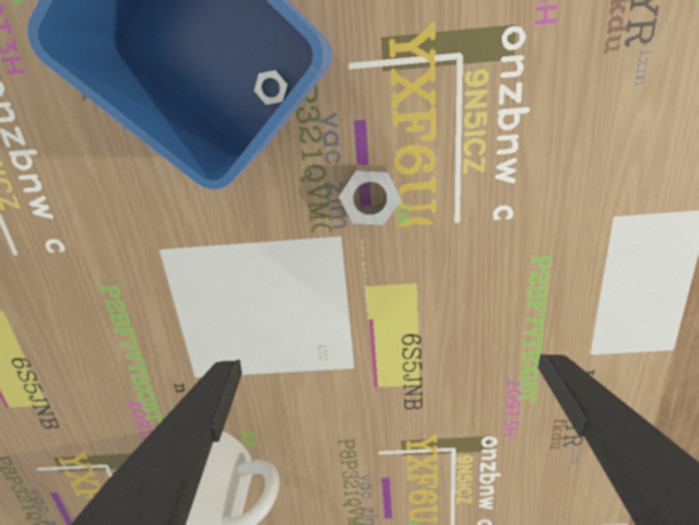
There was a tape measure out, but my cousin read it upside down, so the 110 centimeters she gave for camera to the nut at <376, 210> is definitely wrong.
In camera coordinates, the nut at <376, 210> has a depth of 27.7 centimeters.
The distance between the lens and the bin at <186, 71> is 25.3 centimeters.
